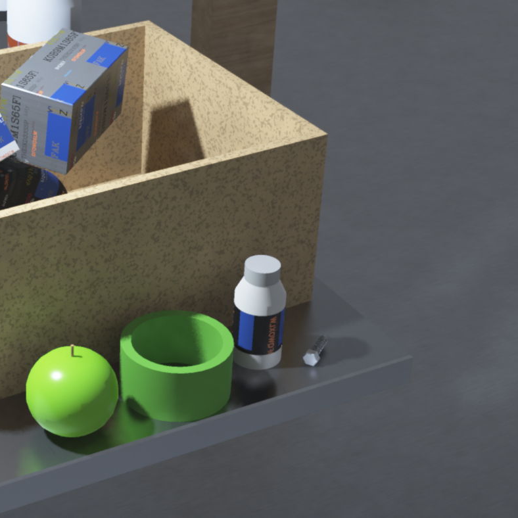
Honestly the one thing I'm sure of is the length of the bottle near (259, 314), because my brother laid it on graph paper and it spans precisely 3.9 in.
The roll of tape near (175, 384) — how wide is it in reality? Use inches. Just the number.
3.6

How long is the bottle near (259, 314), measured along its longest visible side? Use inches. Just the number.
3.9

